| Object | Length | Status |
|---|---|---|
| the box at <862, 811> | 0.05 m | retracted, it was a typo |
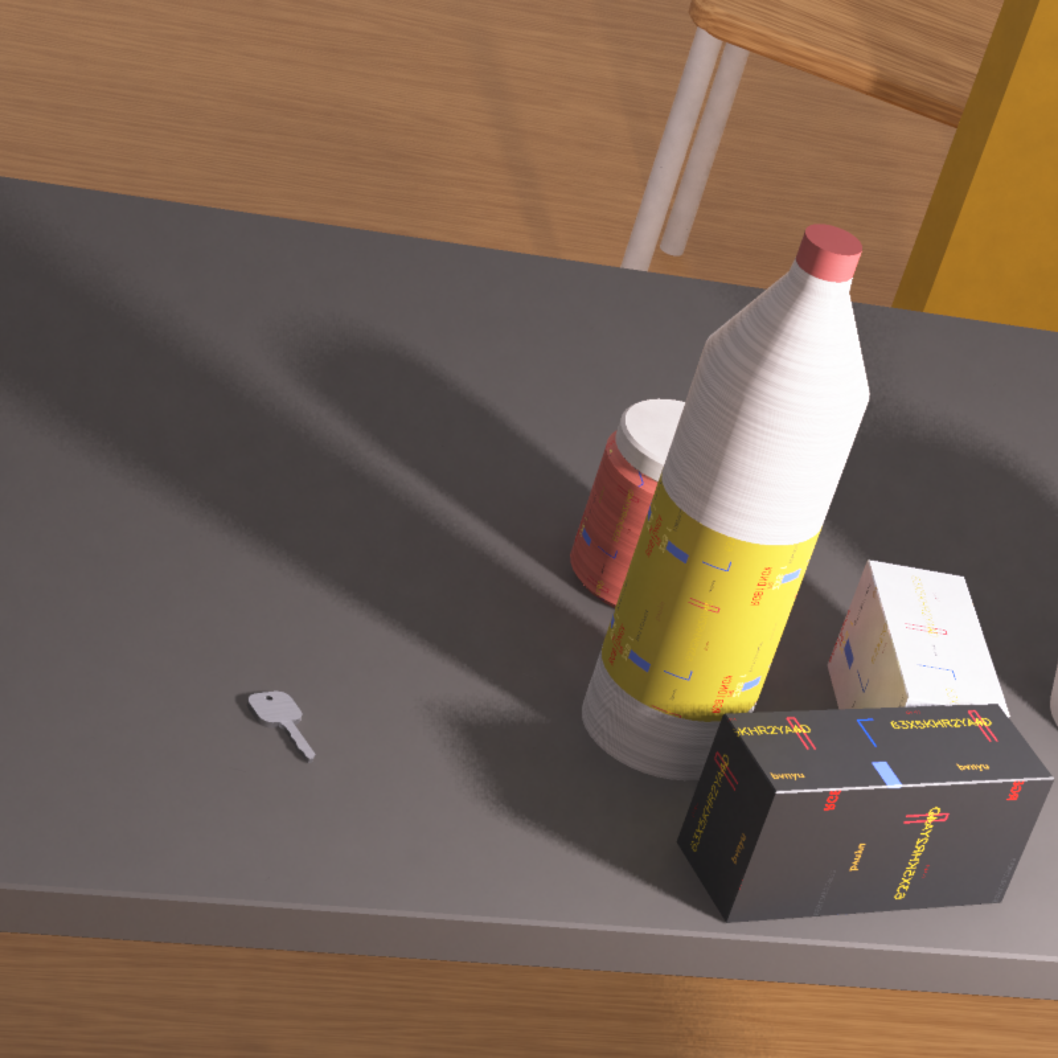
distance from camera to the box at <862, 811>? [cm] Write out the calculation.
Real size ~ 18.7 cm
Opposite edges: (686, 819), (1042, 806)
Apparent size = sqrt((1042 - 686)**2 + (819 - 806)**2) = 356 px
Focal length ~ 3470 px
Depth = focal length * real size / apparent size = 3470 * 18.7 / 356 = 182.3 cm
